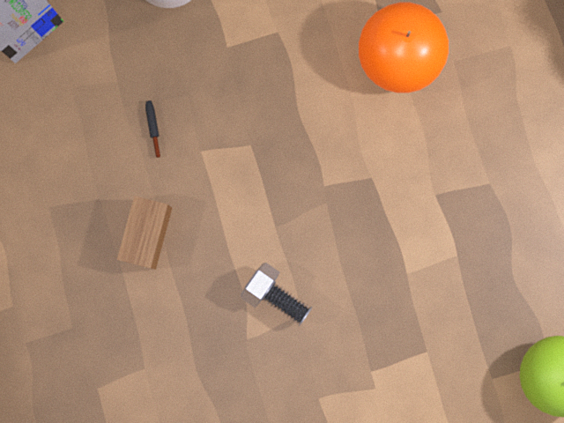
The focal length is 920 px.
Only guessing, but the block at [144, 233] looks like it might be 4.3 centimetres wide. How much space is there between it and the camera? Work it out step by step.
Actual size ~ 3.2 cm
Endpoints: (126, 227), (163, 237)
Size in the image = sqrt((163 - 126)**2 + (237 - 227)**2) = 38 px
Distance from the camera = focal length * actual size / size in the image = 920 * 3.2 / 38 = 77.5 cm
